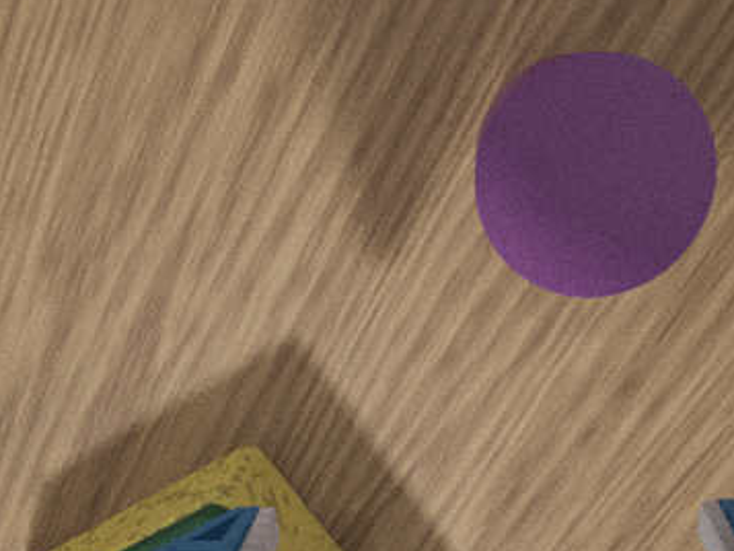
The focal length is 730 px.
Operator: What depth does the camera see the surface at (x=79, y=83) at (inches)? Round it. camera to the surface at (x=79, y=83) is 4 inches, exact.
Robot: 4 inches
